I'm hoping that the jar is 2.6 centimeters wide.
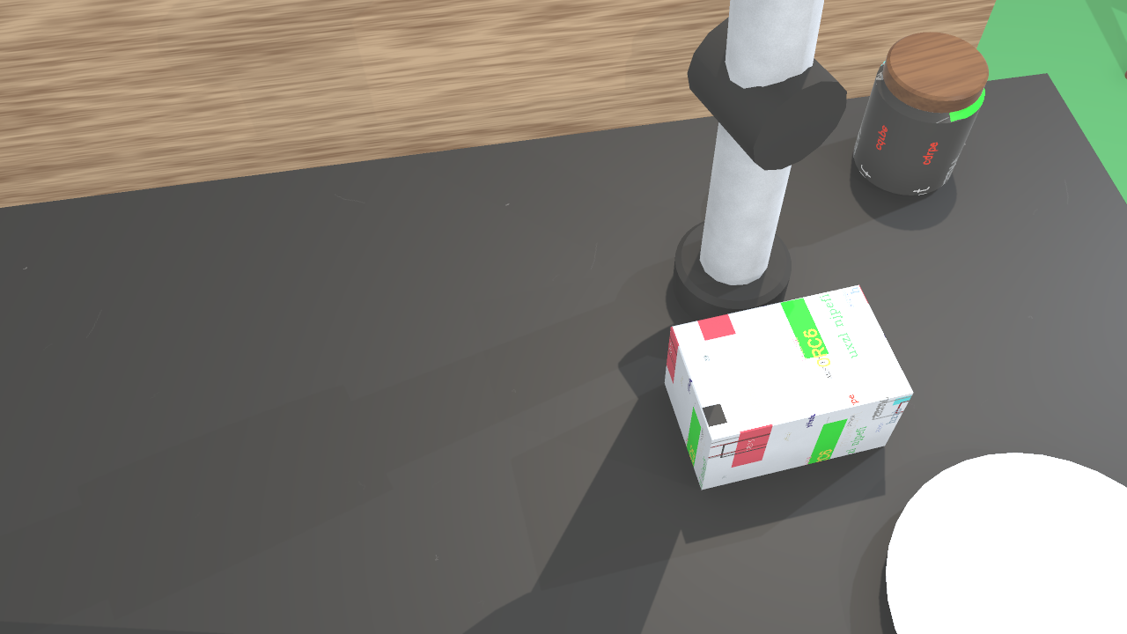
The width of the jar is 7.3 centimeters.
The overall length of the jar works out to 11.6 centimeters.
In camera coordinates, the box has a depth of 58.3 centimeters.
